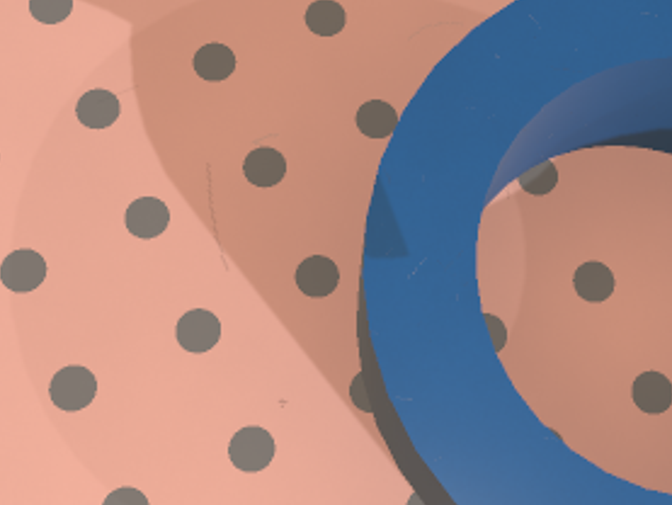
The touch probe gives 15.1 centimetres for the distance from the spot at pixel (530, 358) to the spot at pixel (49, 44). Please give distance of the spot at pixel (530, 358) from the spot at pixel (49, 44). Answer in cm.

I get 15.1 centimetres.

